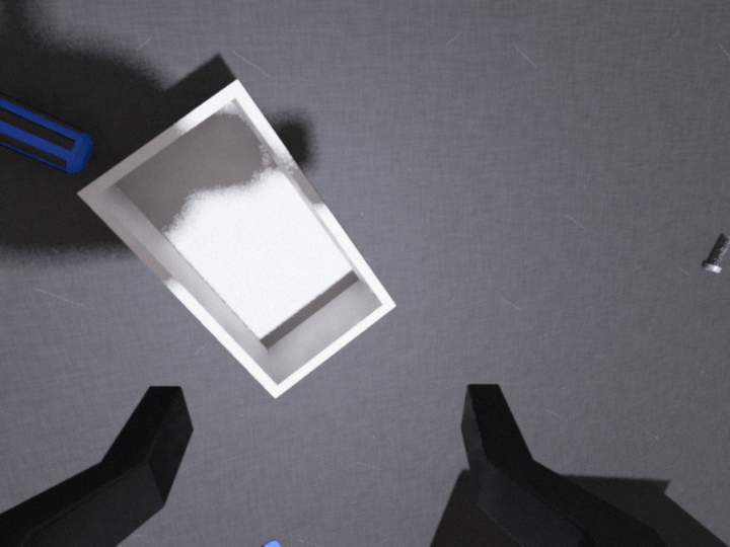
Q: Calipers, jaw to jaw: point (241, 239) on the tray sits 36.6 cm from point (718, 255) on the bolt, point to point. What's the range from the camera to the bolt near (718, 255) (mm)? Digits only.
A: 375
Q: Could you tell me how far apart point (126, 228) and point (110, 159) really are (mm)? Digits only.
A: 52
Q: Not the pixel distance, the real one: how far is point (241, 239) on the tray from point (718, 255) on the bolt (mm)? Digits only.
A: 366
